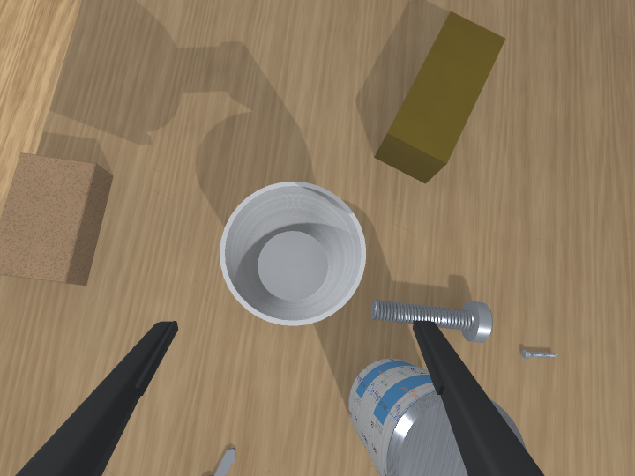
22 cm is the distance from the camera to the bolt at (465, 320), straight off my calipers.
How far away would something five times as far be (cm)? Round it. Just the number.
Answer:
110
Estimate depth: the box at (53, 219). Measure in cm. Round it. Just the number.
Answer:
21
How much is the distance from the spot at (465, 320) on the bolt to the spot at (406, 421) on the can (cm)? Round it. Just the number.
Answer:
10
